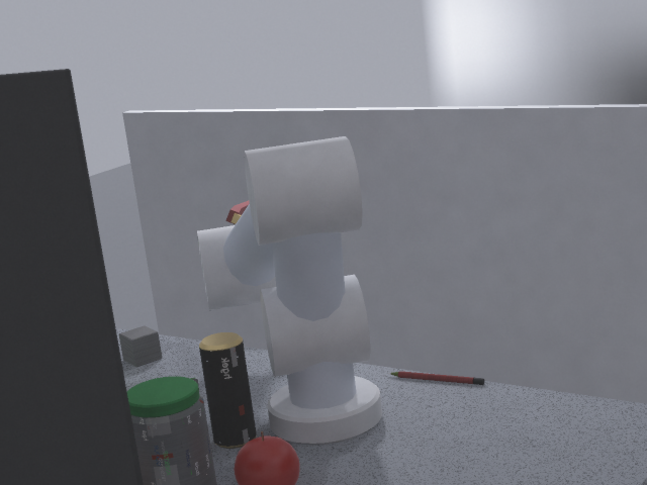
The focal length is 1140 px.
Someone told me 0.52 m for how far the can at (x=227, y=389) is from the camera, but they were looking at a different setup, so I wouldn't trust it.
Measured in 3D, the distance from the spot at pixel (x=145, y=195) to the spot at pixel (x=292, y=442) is 1 m.
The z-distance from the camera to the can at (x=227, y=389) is 1.36 m.
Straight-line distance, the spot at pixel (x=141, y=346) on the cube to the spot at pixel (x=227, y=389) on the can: 0.37 m.
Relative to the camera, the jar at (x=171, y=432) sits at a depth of 1.21 m.
